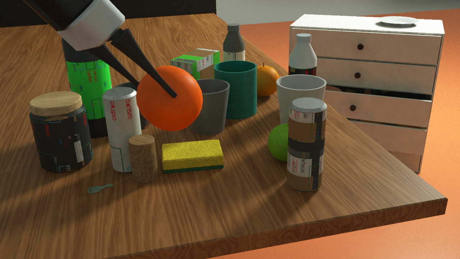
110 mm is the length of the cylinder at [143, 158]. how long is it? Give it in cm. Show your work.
True span = 11.0 cm (given)
So the length is 11.0 cm.
